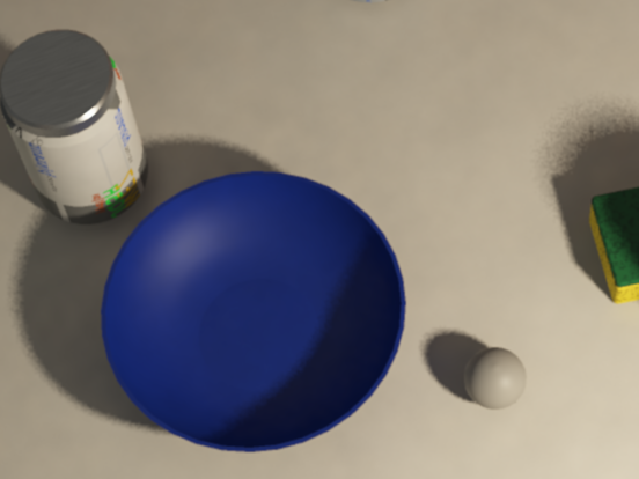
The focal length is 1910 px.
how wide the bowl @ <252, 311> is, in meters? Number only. 0.2
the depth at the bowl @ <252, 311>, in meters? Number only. 1.28
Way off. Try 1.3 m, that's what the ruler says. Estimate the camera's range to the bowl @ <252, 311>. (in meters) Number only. 1.3
